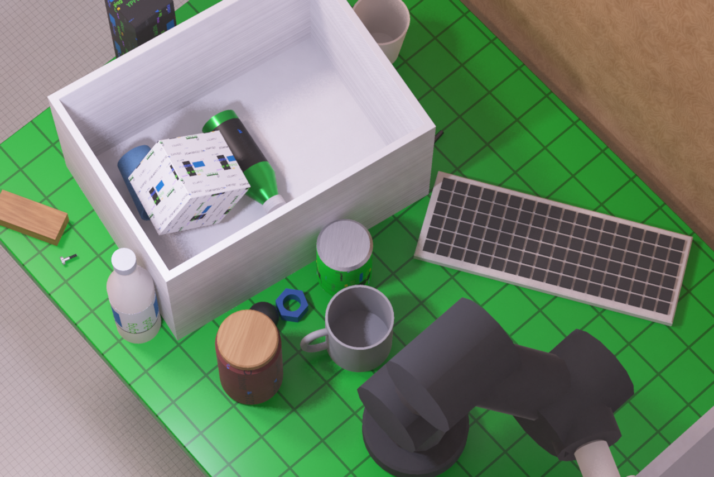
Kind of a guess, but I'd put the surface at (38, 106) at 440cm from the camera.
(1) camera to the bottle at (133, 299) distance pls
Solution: 276cm
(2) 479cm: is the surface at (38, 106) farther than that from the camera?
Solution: no
